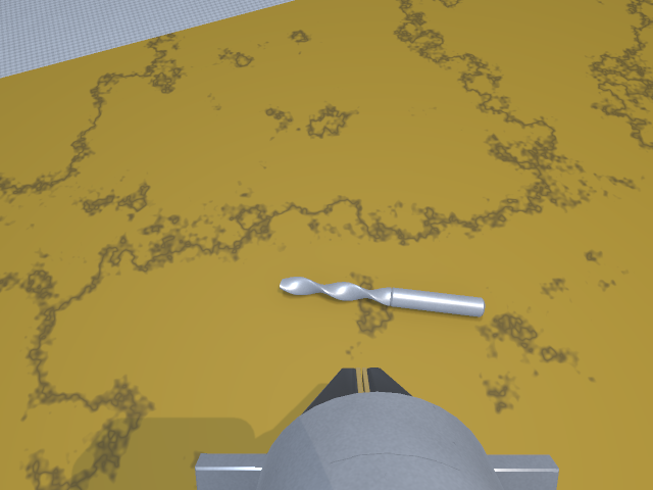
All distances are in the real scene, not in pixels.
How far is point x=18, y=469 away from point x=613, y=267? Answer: 13.1 inches
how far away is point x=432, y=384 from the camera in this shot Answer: 8.4 inches
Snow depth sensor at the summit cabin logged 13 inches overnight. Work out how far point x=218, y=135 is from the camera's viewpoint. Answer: 11.7 inches
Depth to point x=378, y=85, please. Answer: 12.5 inches
